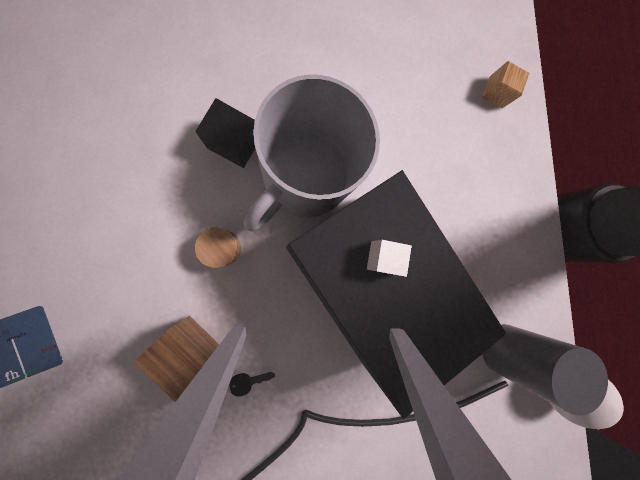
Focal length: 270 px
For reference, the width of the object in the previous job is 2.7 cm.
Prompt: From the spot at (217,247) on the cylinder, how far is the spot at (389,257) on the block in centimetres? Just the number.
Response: 14.7

